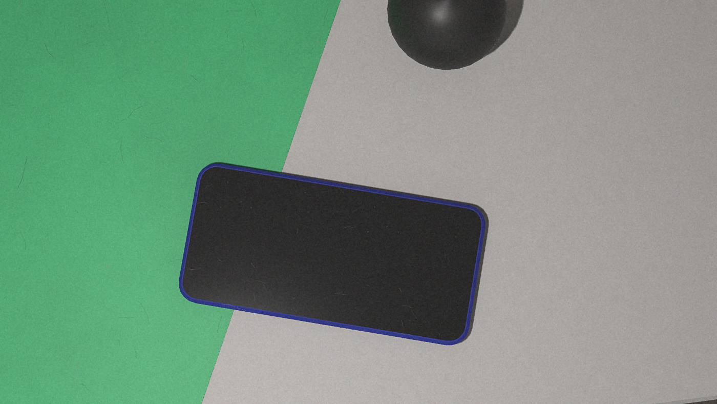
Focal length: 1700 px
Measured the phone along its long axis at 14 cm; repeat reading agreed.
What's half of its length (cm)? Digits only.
7

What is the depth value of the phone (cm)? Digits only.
81.5

